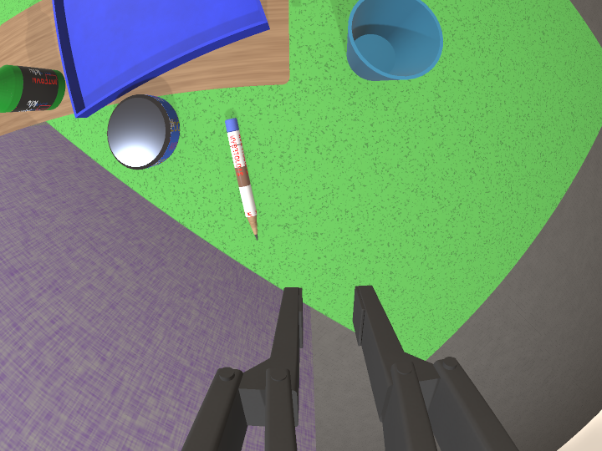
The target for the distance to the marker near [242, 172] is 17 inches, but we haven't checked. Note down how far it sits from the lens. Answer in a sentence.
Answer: It's roughly 12.7 inches from the lens.
